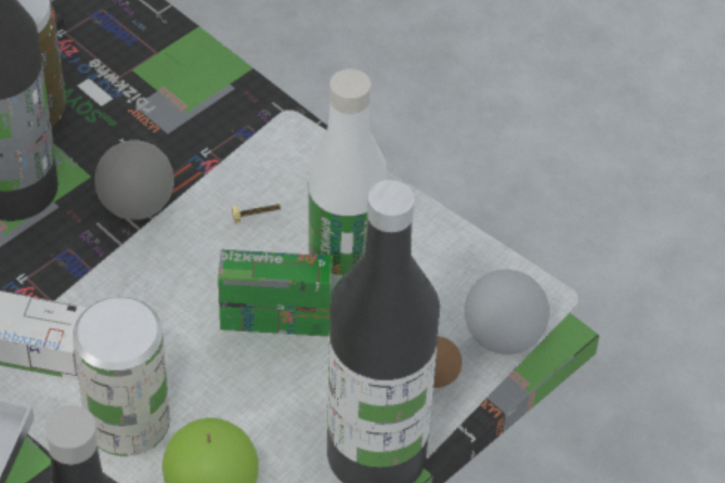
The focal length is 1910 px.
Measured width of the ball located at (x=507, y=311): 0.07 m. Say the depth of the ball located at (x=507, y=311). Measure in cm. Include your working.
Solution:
True span = 7.0 cm (your figure)
Endpoints: (476, 281), (537, 342)
Span in pixels = √((537 - 476)² + (342 - 281)²) = 86 px
Distance from the camera = focal length × true span / span in pixels = 1910 × 7.0 / 86 = 155.5 cm
